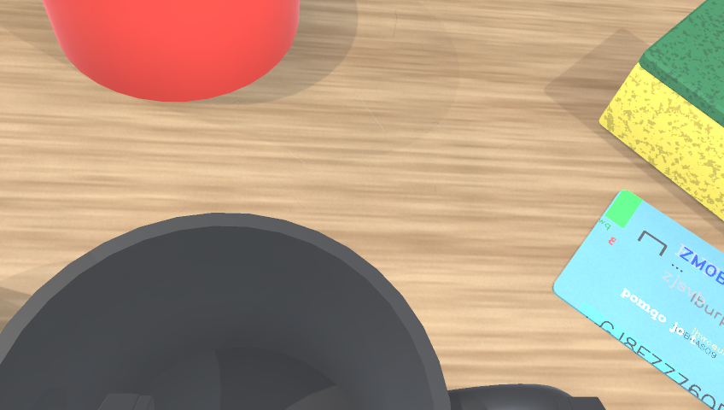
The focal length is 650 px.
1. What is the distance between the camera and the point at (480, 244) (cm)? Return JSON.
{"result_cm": 21.9}
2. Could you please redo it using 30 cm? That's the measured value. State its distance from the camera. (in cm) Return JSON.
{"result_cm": 30}
